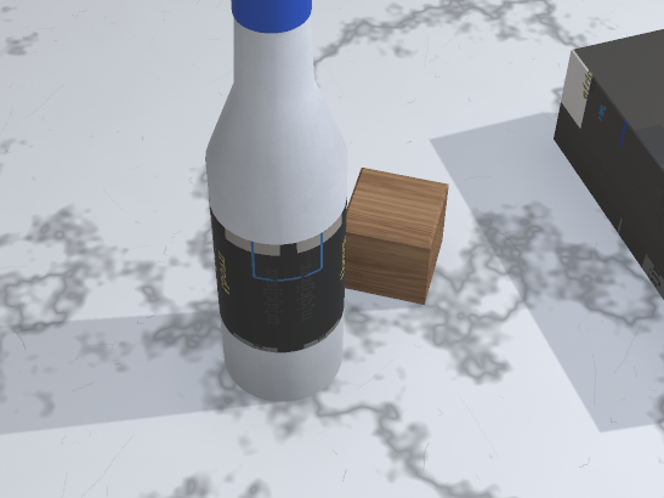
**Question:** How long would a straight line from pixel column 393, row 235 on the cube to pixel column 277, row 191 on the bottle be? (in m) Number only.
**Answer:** 0.129

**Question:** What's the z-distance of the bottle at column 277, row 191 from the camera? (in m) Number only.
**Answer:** 0.485

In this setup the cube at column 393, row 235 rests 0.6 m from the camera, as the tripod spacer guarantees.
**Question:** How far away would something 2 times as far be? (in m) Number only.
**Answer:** 1.2

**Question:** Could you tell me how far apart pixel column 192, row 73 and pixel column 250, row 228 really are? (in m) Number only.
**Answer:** 0.277

